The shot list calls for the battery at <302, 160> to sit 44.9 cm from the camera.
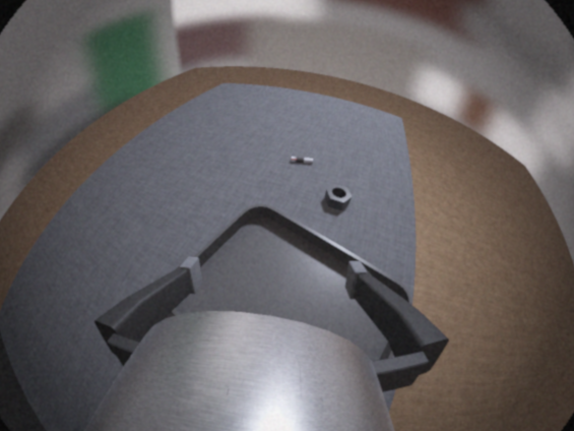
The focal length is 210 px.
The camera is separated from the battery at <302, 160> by 41.7 cm.
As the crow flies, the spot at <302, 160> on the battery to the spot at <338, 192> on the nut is 10.8 cm.
